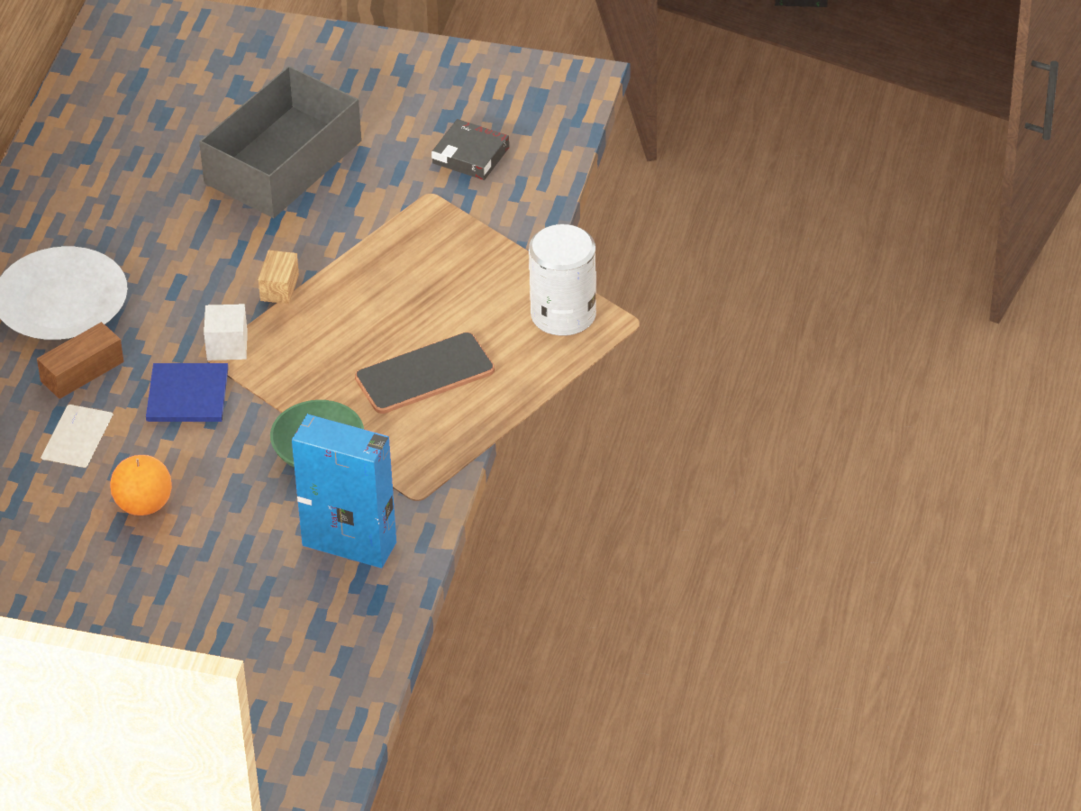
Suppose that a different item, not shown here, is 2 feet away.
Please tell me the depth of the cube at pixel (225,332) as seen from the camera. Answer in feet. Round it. roughly 13 feet
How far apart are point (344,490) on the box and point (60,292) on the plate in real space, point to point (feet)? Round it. roughly 2 feet
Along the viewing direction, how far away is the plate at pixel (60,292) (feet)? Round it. roughly 14 feet
